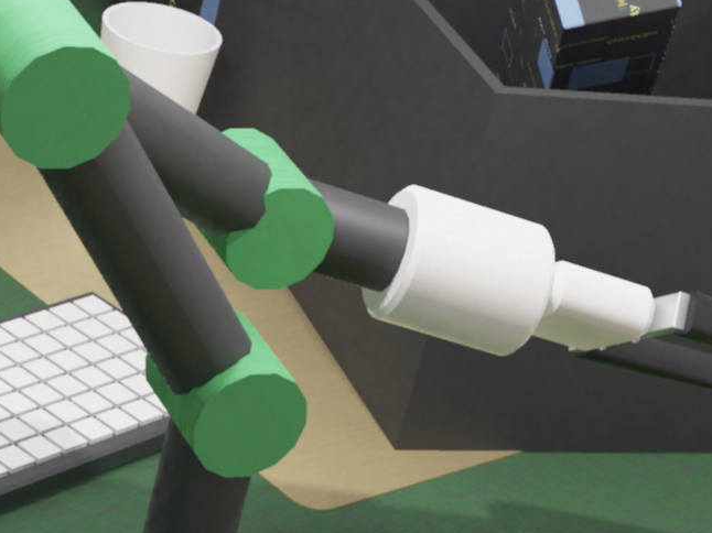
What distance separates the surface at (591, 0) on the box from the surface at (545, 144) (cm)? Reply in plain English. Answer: It comes to 11.8 cm.
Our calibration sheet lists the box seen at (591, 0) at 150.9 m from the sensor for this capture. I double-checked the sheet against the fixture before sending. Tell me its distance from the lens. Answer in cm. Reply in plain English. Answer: That 150.9 m doesn't fit this picture. I'd estimate 150.9 cm.
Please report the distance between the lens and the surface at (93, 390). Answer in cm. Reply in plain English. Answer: About 145.2 cm from the camera.
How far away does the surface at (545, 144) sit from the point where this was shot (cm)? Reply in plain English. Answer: About 143.2 cm.
